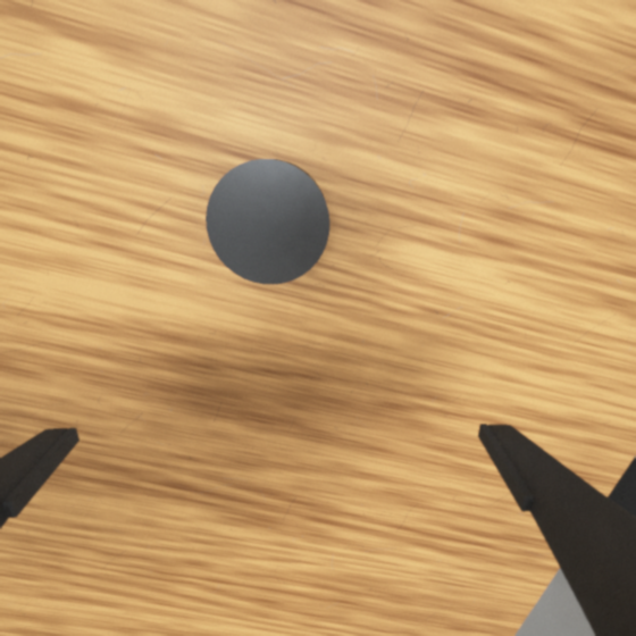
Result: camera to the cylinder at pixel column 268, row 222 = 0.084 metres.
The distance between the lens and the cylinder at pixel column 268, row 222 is 0.084 metres.
